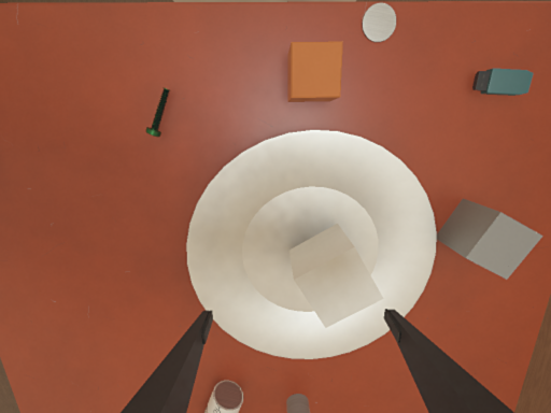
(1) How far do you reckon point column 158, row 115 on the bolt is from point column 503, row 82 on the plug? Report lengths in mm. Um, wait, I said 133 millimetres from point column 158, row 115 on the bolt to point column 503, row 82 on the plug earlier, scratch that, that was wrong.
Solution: 273
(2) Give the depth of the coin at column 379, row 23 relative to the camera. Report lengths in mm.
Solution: 207
